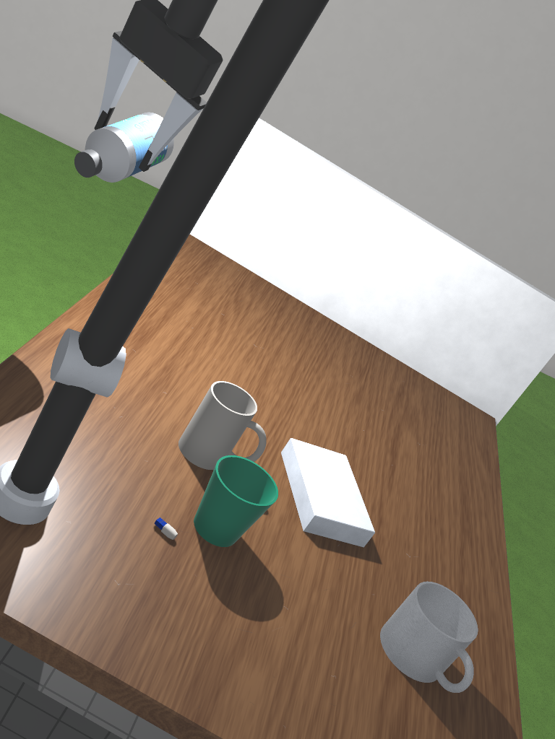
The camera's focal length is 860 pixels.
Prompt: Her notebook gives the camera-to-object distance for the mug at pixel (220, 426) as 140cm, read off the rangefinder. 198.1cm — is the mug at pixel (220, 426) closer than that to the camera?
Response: Yes

